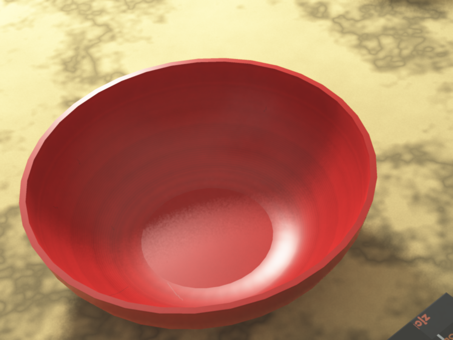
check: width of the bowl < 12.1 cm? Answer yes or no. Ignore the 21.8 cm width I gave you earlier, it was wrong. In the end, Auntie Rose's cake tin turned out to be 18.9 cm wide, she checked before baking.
no
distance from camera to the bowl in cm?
That's 47.3 cm.
